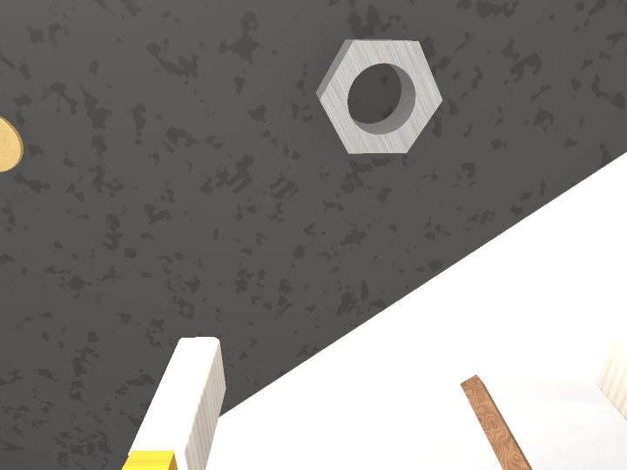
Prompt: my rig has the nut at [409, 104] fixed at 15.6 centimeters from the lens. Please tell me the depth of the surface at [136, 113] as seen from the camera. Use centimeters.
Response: 16.5 cm.

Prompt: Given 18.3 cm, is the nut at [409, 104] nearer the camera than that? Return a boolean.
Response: True

